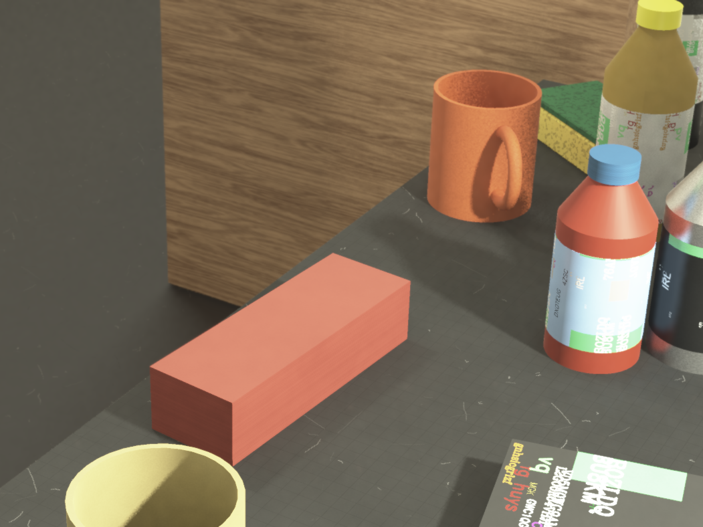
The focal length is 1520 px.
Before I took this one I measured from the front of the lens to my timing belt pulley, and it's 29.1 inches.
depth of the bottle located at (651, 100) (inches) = 40.4
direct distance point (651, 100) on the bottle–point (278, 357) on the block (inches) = 13.5
